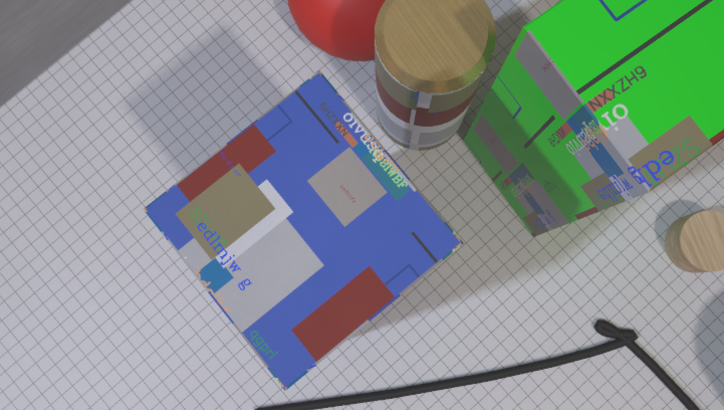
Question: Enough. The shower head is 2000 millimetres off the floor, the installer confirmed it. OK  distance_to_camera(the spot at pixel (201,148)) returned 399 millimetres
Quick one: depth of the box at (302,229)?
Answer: The depth is 206 millimetres.

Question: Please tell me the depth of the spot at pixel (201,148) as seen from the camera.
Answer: 399 millimetres, going by the figure you gave.

